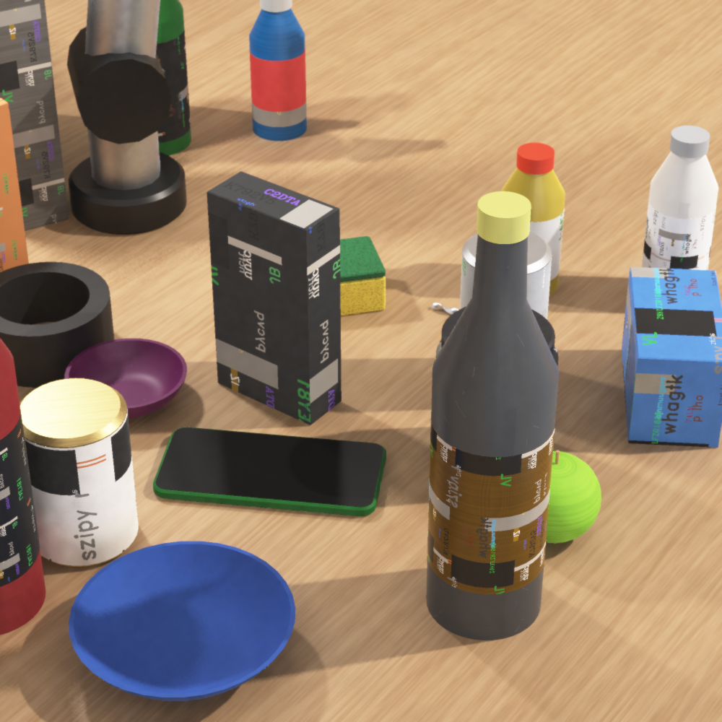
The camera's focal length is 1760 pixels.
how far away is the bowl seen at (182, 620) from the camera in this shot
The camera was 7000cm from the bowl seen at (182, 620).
I think there's been a mix-up: it looks like 114.5cm, not 7000cm.

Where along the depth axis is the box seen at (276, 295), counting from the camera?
127.6cm

